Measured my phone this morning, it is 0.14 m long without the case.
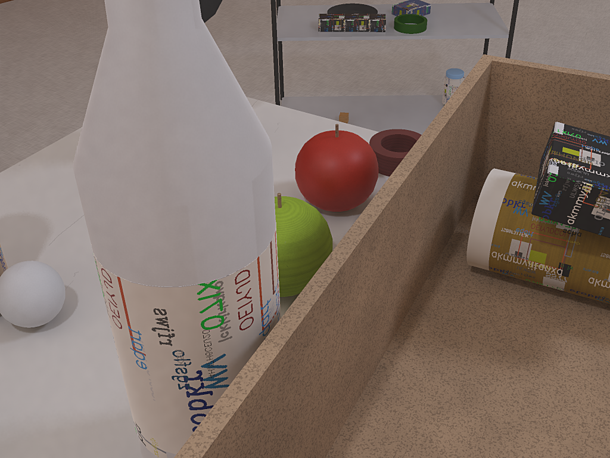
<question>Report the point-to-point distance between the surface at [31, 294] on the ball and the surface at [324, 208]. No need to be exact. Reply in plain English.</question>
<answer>About 0.22 m apart.</answer>
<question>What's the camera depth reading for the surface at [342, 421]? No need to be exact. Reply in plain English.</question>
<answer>0.39 m from the camera.</answer>
